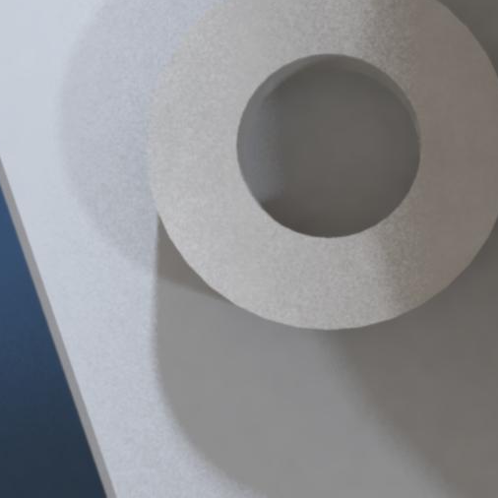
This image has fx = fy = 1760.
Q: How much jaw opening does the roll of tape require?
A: roughly 6.3 cm
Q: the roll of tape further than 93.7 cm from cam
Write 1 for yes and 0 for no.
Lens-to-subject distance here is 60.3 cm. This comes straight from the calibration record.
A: 0
